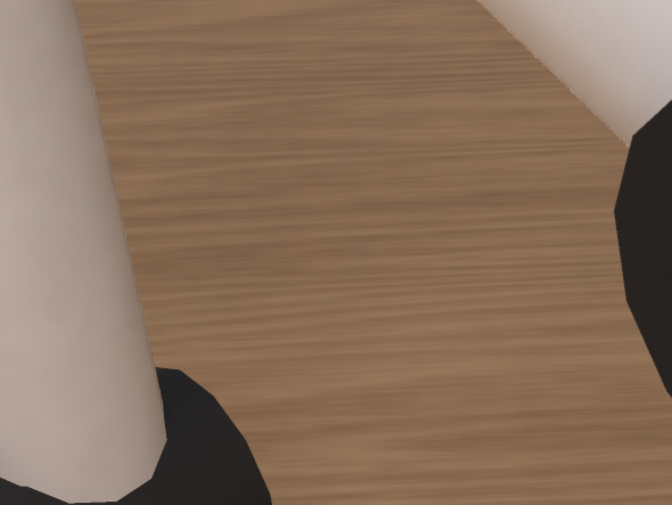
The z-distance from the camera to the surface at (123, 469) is 35.8 inches.
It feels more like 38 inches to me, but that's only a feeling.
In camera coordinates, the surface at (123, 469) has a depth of 35.8 inches.
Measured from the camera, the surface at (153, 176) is 58.3 inches away.
